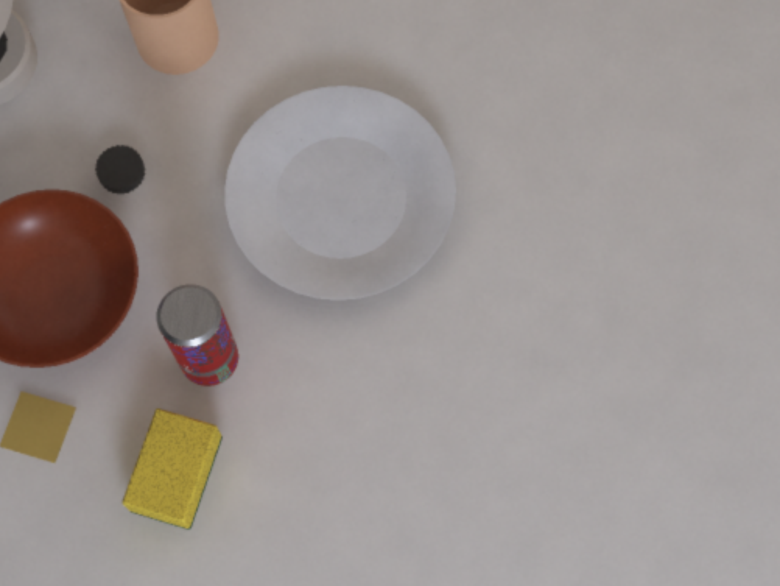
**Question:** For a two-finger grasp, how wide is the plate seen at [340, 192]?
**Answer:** 211 mm

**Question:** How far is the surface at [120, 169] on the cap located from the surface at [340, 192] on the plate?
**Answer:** 205 mm

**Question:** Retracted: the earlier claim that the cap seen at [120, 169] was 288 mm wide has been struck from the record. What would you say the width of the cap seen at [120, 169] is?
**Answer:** 47 mm

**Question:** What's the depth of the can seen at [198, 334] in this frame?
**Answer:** 1187 mm

